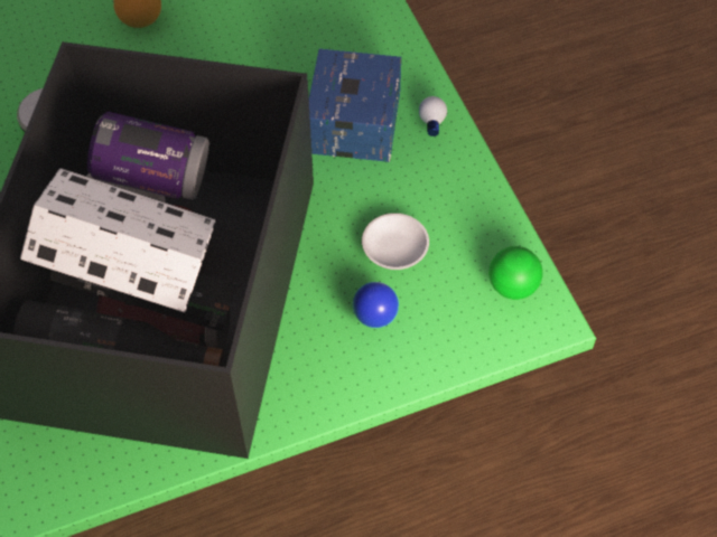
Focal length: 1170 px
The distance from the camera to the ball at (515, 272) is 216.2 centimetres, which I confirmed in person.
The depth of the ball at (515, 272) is 216.2 centimetres.
